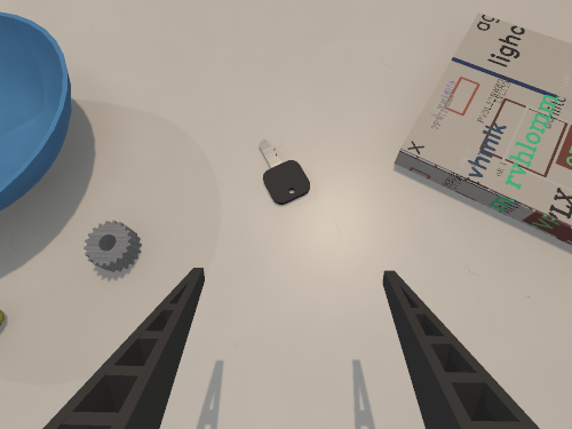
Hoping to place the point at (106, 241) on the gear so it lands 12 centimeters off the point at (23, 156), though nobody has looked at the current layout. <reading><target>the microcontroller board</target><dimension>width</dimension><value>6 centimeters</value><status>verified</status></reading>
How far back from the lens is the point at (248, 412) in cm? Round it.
18 centimeters

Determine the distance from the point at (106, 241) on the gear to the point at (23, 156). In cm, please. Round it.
10 centimeters

